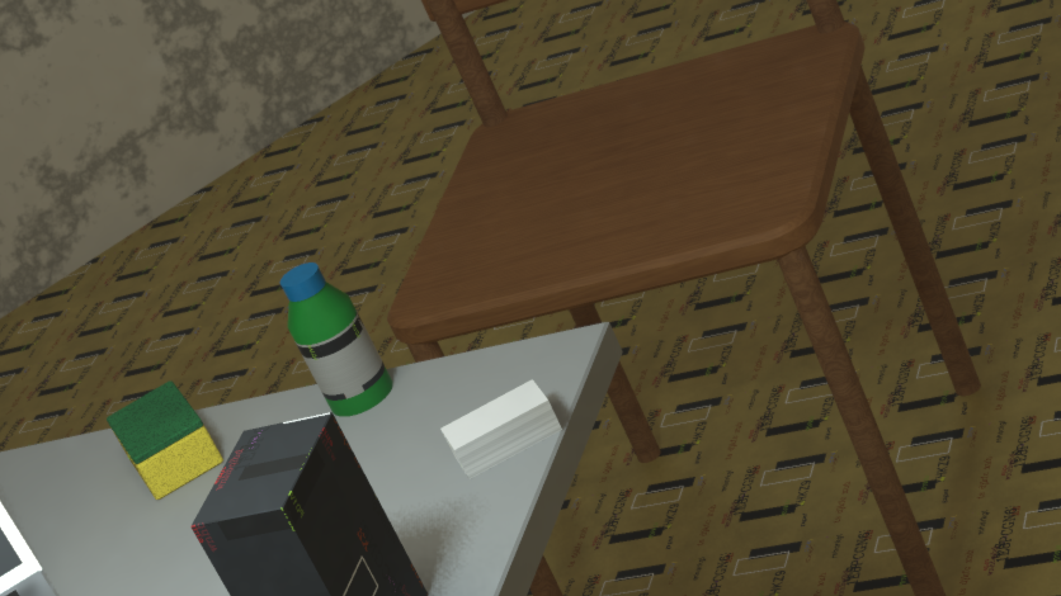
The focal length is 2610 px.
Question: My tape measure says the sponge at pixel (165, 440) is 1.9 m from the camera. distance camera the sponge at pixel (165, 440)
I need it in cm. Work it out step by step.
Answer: Distance ≈ 190.0 cm (as stated)
No estimate is needed, so the answer is 190.0 cm.
